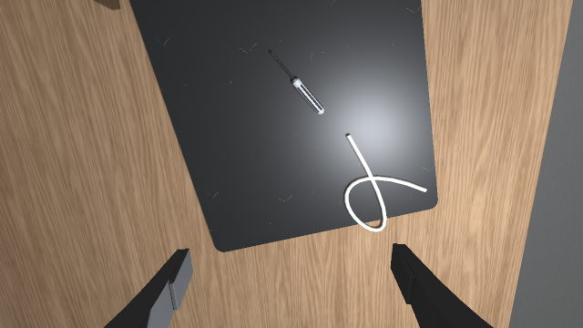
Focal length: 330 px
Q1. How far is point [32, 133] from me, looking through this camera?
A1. approximately 453 millimeters

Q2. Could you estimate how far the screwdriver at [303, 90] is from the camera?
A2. approximately 431 millimeters

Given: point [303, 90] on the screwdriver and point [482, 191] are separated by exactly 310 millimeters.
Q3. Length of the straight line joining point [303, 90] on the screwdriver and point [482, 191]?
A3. 310 millimeters

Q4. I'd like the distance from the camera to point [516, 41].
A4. approximately 431 millimeters

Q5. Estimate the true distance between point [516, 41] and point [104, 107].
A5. approximately 546 millimeters

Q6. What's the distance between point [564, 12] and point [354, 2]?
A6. approximately 267 millimeters

